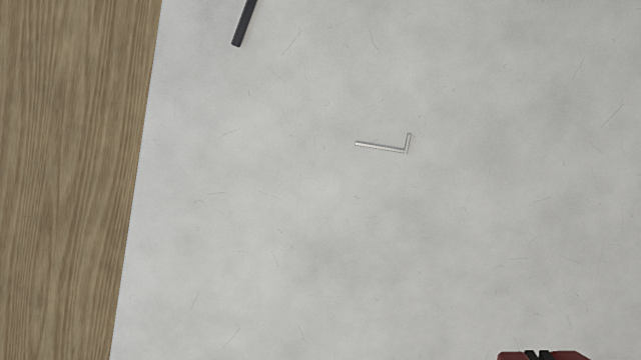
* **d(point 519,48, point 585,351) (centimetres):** 24
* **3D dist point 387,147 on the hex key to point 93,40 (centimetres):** 83
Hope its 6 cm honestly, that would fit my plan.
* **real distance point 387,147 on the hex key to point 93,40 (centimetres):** 83
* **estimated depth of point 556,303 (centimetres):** 43
